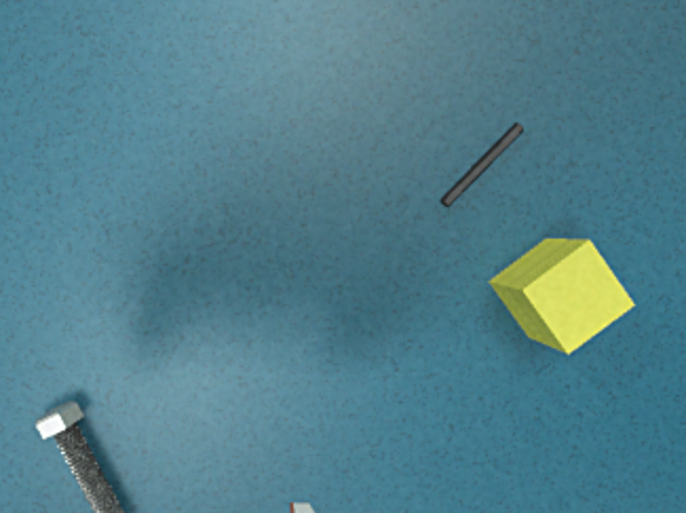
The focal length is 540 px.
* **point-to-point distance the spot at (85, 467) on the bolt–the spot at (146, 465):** 2.4 centimeters
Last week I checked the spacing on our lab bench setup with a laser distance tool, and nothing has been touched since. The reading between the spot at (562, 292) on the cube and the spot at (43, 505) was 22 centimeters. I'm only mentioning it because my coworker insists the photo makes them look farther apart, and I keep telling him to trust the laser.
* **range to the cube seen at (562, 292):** 20 centimeters
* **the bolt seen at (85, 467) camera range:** 19.6 centimeters
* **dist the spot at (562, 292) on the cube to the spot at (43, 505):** 22 centimeters
